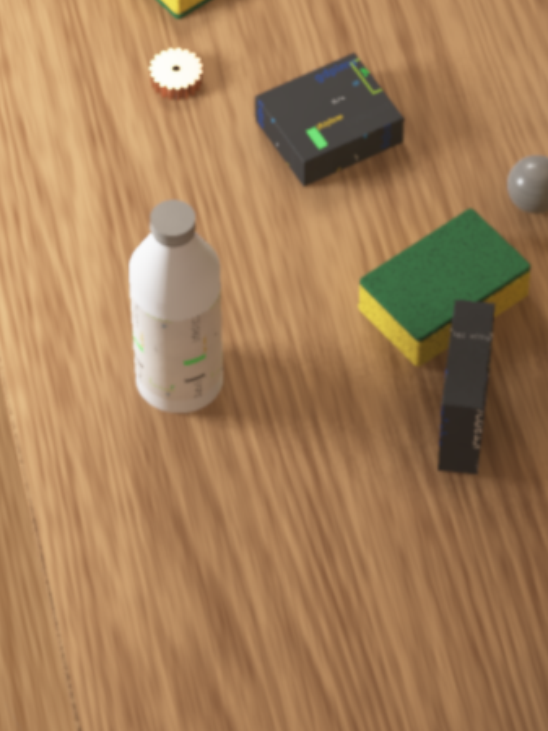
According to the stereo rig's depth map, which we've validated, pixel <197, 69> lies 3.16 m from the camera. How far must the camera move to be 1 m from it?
2.16 m
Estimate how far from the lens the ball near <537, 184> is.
about 3.05 m
